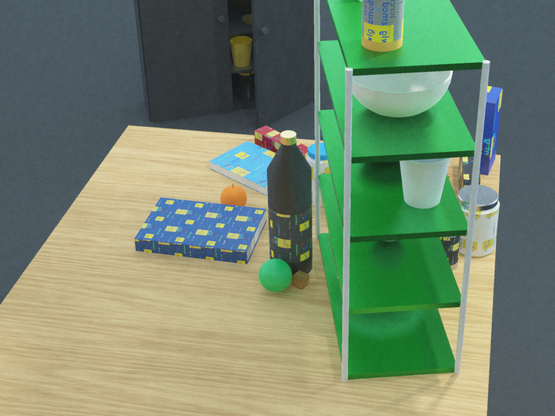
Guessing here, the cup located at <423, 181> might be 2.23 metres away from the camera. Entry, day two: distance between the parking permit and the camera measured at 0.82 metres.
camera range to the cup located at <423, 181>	1.65 metres
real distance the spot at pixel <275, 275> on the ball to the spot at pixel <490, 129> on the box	0.68 metres
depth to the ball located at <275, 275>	1.97 metres
